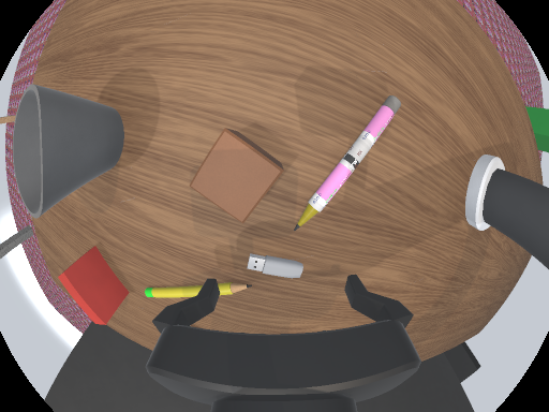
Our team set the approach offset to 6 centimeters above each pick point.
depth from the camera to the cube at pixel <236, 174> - 9 centimeters
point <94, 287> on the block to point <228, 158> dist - 21 centimeters
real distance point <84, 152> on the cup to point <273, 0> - 16 centimeters
